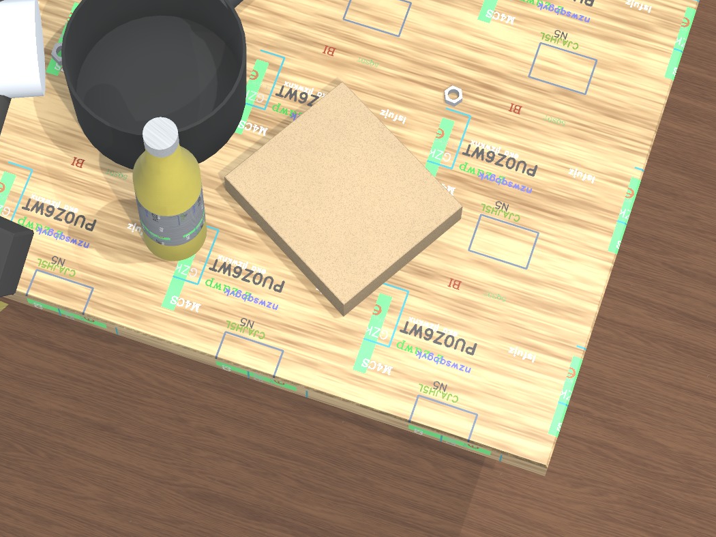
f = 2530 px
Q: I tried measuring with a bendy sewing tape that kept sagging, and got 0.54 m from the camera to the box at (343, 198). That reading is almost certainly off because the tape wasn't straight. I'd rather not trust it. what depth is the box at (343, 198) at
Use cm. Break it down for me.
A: Real size ≈ 17.2 cm
Edges: (281, 130), (406, 264)
Size in pixels = √((406 − 281)² + (264 − 130)²) = 183 px
Distance from the camera = focal length × real size ÷ size in pixels = 2530 × 17.2 ÷ 183 = 237.8 cm
